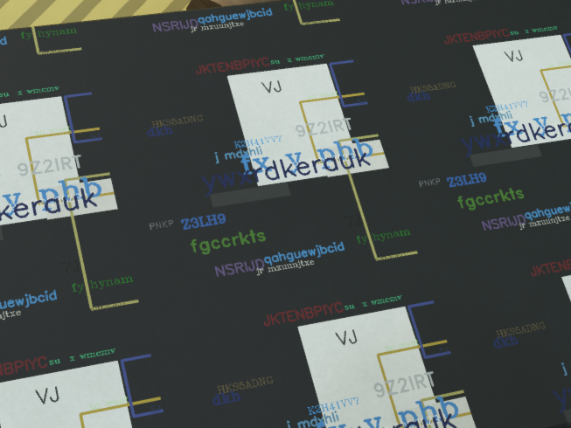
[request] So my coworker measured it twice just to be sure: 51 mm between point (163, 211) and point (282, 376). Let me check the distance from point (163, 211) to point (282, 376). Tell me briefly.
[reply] Straight line: 51 mm.
